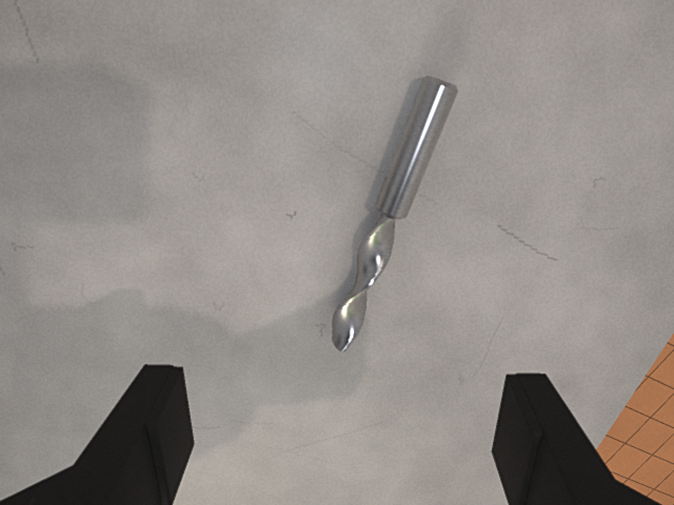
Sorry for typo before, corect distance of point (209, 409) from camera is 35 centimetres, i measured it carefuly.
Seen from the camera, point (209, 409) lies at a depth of 35 centimetres.
